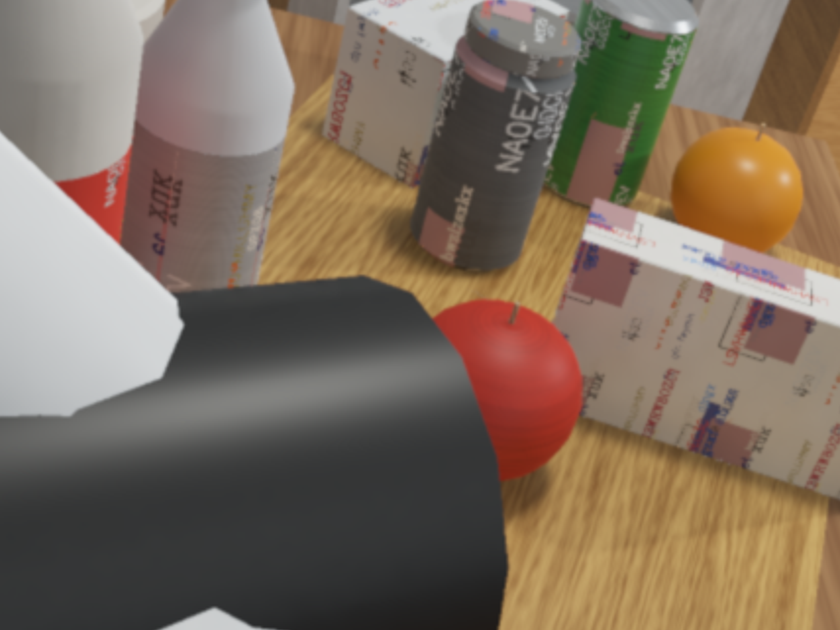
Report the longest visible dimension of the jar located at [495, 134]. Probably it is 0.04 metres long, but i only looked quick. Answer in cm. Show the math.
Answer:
Distance ≈ 74.6 cm
Opposite edges: (459, 267), (531, 4)
Apparent span = √((531 - 459)² + (267 - 4)²) = 273 px
Focal length ≈ 1470 px
Actual span = distance × apparent span / focal length = 74.6 × 273 / 1470 = 13.9 cm
